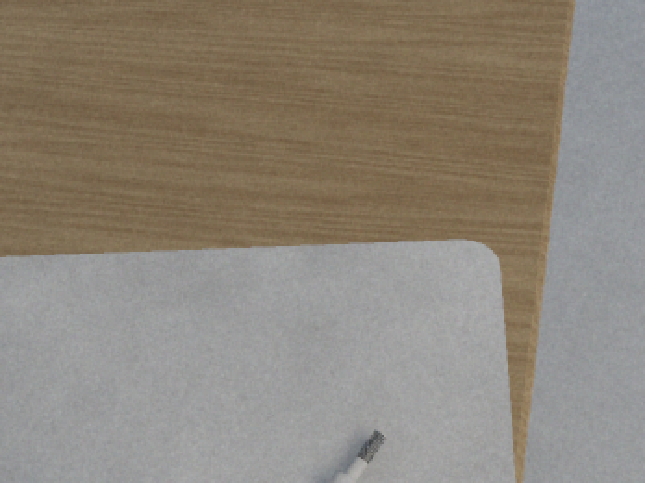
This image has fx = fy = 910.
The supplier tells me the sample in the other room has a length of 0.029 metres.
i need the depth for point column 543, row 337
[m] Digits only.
1.337

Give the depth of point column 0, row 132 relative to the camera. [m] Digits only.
0.342

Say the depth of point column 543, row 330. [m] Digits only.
1.346

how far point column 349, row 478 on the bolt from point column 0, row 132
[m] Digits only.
0.194

